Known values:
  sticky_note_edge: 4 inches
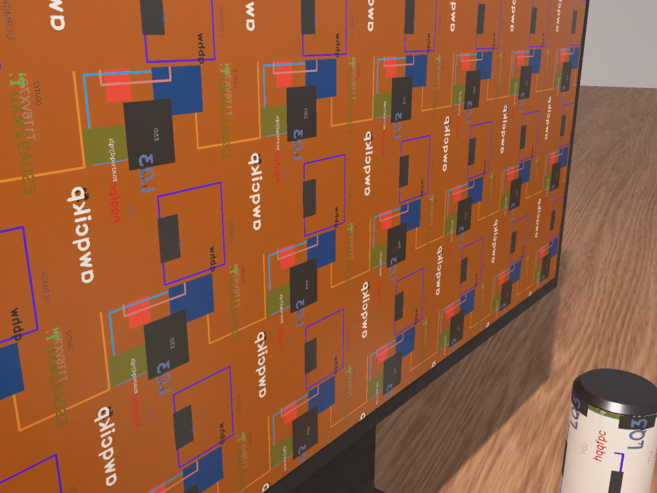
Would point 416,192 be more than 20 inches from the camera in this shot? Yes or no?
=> No
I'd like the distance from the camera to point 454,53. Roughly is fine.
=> About 14 inches
